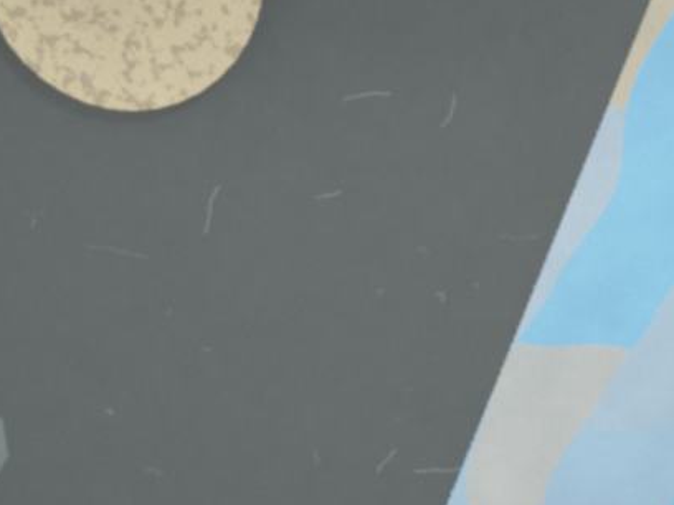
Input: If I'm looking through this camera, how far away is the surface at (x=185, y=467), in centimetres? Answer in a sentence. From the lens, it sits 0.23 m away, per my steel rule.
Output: The depth is 23 centimetres.
